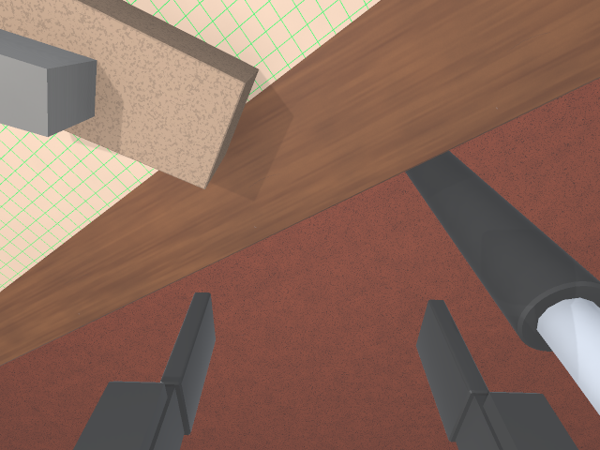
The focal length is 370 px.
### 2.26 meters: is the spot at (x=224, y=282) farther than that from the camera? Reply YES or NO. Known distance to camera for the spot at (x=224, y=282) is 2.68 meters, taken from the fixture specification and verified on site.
YES

